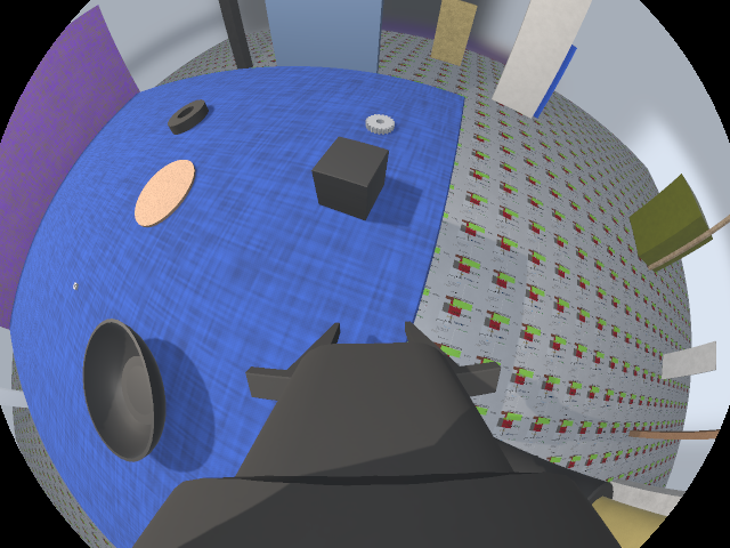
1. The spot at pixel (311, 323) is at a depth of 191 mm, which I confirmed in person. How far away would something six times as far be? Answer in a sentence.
That would be 1146 mm.
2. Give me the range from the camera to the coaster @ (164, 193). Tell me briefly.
232 mm.
